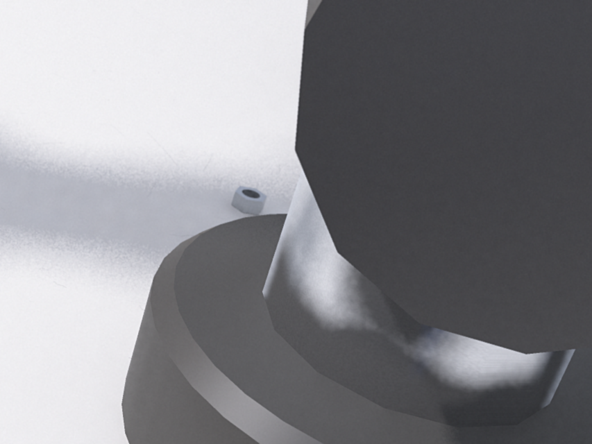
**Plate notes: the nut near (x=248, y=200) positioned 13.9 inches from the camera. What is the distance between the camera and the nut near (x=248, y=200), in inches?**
13.9 inches

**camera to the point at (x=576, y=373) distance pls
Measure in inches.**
Approximately 9.7 inches

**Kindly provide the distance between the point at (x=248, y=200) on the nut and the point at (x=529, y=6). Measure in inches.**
Approximately 7.8 inches

